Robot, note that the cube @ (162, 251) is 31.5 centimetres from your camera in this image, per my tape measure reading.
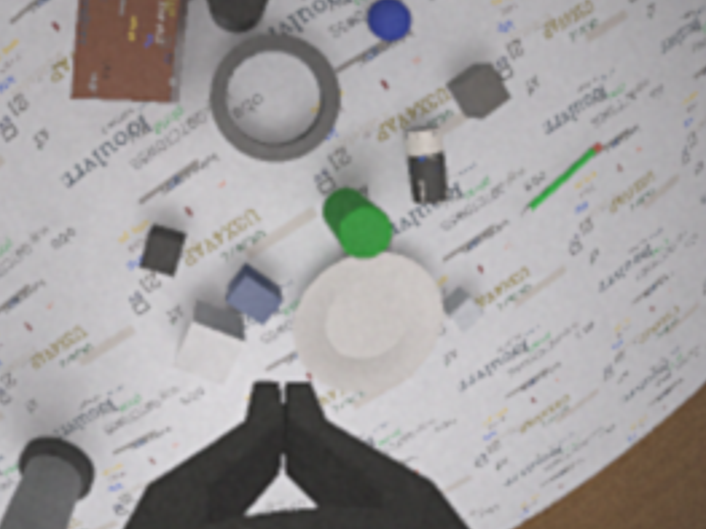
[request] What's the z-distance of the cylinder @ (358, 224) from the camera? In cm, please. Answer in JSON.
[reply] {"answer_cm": 30.2}
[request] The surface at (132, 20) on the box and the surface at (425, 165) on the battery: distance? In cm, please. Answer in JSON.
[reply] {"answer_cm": 21.1}
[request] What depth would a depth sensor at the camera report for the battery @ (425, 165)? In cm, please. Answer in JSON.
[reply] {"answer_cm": 33.7}
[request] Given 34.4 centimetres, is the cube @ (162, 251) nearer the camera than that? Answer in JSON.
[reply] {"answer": true}
